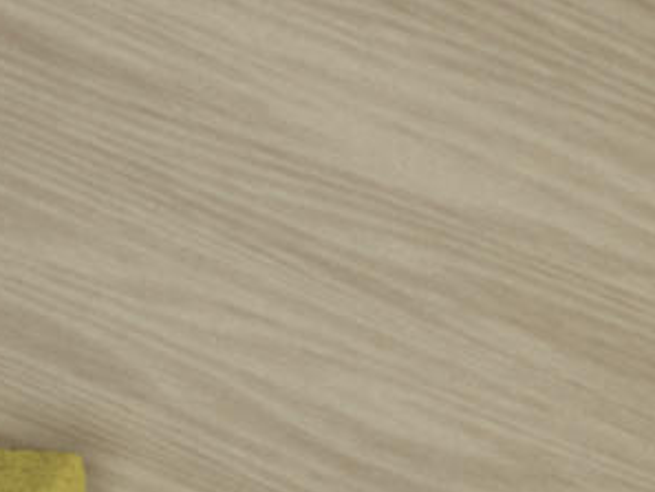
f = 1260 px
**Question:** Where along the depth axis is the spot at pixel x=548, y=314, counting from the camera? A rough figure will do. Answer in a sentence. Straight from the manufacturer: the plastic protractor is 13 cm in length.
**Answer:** The distance between the lens and the spot at pixel x=548, y=314 is 28 cm.

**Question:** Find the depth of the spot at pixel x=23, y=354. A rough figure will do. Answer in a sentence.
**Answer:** The z-distance from the camera to the spot at pixel x=23, y=354 is 30 cm.

